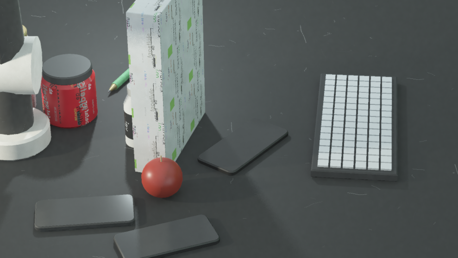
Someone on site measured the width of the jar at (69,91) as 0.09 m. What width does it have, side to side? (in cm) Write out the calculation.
Actual size ≈ 9.0 cm (from the question)
No estimate is needed, so the answer is 9.0 cm.
